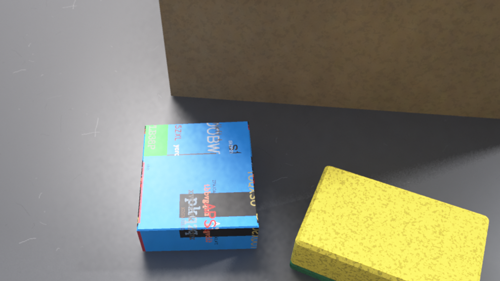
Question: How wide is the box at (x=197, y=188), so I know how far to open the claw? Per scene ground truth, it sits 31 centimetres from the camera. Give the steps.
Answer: Distance: about 31.0 cm (your figure)
Opposite edges: (140, 187), (253, 184)
Size in the image = sqrt((253 - 140)^2 + (187 - 184)^2) = 113 px
Focal length: about 470 px
Physical size = distance * size in the image / focal length = 31.0 * 113 / 470 = 7.5 cm
